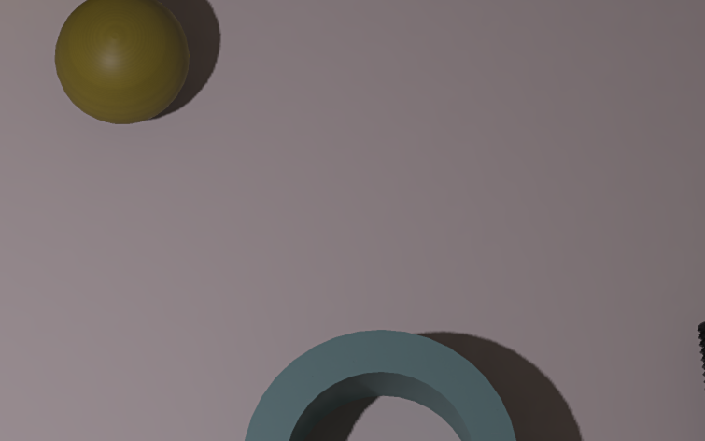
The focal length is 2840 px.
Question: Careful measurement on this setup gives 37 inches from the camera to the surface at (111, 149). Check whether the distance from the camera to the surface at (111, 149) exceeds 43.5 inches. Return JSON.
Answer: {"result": false}

